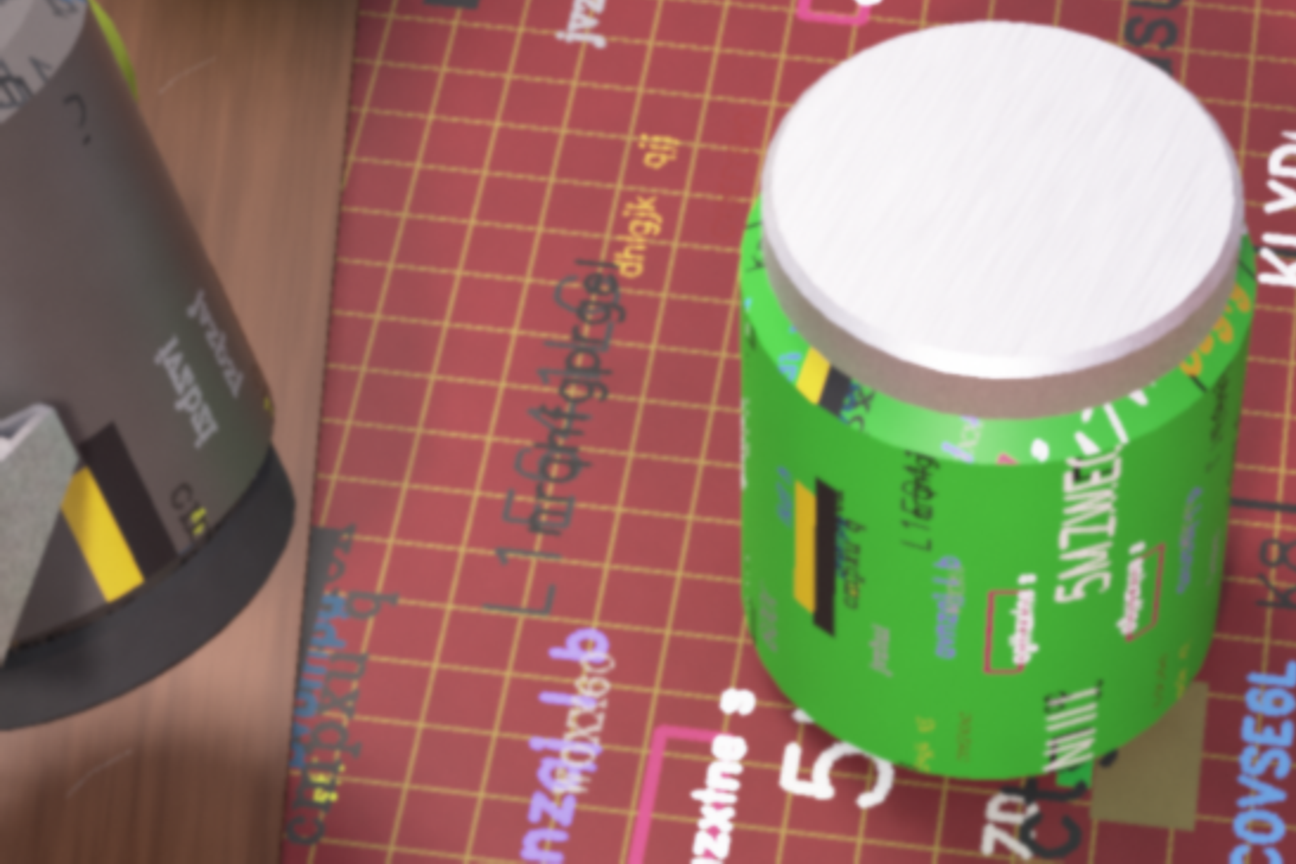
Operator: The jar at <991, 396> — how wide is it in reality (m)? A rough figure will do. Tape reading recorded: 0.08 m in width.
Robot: 0.08 m.
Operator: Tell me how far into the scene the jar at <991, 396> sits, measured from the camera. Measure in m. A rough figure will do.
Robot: Approx. 0.7 m.
